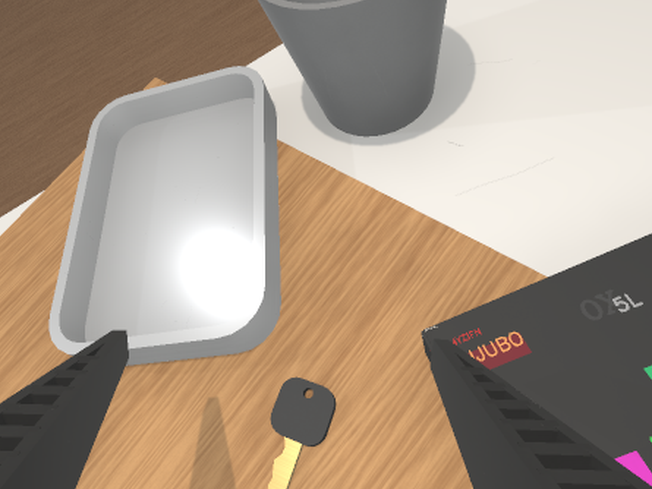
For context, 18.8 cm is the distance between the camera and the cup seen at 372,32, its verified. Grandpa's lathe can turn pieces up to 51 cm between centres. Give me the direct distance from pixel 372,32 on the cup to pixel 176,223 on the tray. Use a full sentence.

A straight line from pixel 372,32 on the cup to pixel 176,223 on the tray would be 13.3 cm long.

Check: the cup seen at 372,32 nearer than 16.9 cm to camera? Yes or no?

No.

